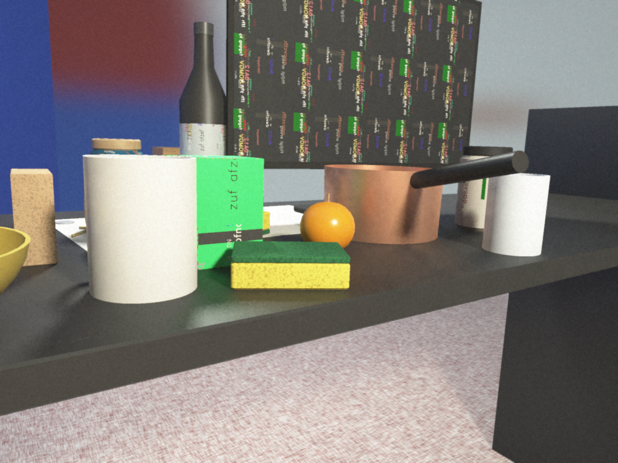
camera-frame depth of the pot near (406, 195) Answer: 628 millimetres
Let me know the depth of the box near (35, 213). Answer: 470 millimetres
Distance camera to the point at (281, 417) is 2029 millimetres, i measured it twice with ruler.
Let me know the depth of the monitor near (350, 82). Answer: 901 millimetres
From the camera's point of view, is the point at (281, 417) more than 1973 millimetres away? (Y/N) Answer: Y
